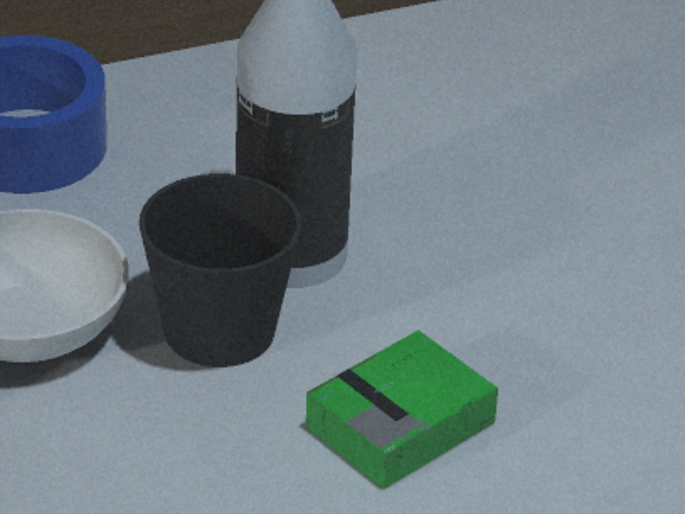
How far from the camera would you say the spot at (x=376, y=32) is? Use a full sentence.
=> The spot at (x=376, y=32) is at a depth of 168cm.
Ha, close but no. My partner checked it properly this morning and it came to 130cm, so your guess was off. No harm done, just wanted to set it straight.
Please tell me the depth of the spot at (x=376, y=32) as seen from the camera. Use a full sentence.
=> The z-distance from the camera to the spot at (x=376, y=32) is 130cm.
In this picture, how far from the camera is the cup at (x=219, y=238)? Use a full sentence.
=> Measured from the camera, the cup at (x=219, y=238) is 111cm away.
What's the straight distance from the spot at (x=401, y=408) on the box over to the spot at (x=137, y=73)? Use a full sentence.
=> From the spot at (x=401, y=408) on the box to the spot at (x=137, y=73) it is 30cm.
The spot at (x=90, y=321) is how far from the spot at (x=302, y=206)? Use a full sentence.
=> The direct distance between the spot at (x=302, y=206) and the spot at (x=90, y=321) works out to 11cm.
